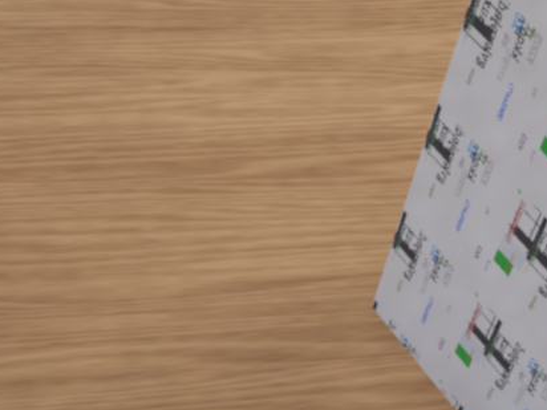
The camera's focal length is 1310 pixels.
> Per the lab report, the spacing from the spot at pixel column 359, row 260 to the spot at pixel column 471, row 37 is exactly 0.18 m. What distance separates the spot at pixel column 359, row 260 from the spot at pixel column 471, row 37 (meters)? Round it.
0.18
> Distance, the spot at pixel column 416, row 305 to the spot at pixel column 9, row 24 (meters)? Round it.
0.28
